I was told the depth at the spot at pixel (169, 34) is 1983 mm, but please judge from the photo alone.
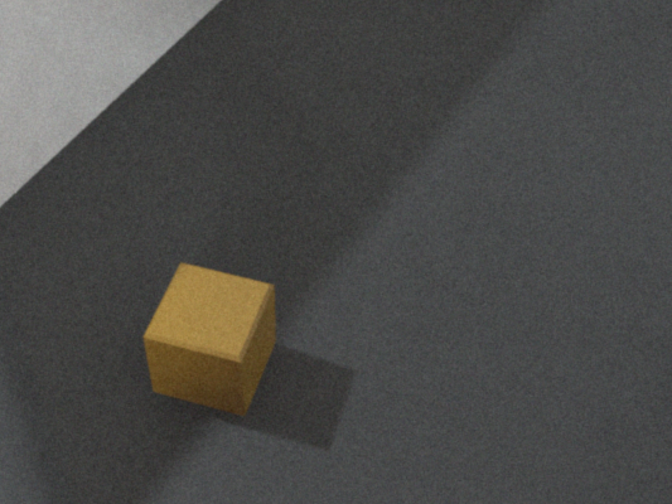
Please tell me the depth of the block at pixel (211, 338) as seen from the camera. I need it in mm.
297 mm
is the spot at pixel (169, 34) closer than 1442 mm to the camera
Yep
